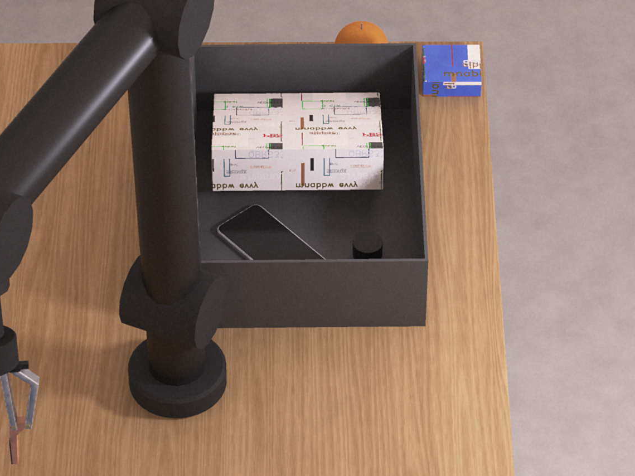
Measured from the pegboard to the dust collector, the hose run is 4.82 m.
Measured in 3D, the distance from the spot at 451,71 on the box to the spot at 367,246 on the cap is 0.35 m.
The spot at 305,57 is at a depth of 3.58 m.
